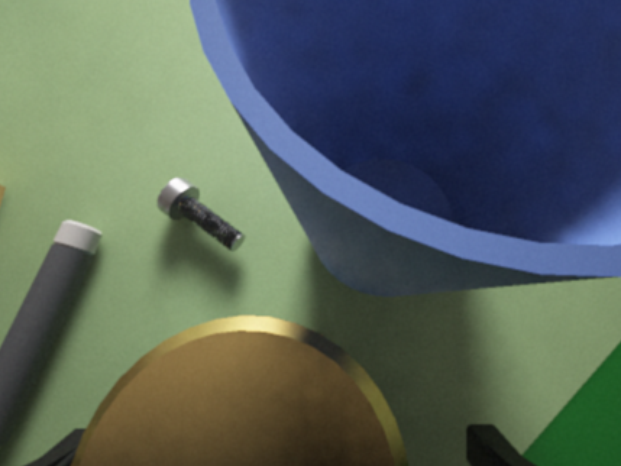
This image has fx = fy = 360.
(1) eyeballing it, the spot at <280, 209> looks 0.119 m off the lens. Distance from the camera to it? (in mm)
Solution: 145
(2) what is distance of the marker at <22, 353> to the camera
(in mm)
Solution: 119
